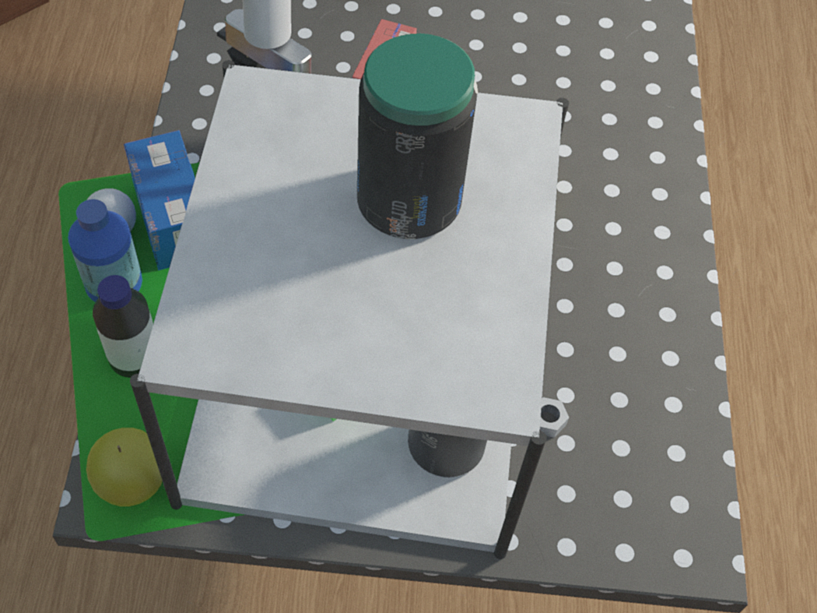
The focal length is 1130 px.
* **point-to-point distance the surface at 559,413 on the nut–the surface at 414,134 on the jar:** 40.2 centimetres
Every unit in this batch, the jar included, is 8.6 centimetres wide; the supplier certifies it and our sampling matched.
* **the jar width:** 8.6 centimetres
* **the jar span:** 16.8 centimetres
